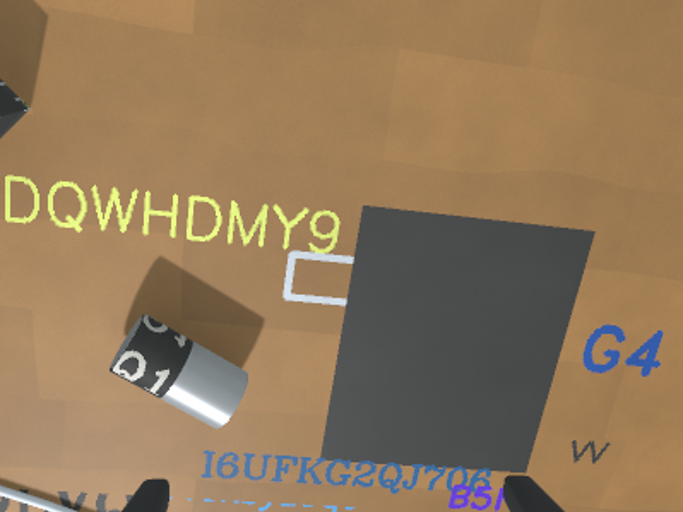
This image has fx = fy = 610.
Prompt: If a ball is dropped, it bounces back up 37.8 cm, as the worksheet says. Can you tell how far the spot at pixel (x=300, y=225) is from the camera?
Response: Approx. 24.7 cm.

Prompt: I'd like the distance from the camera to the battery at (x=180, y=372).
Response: Approx. 23.4 cm.

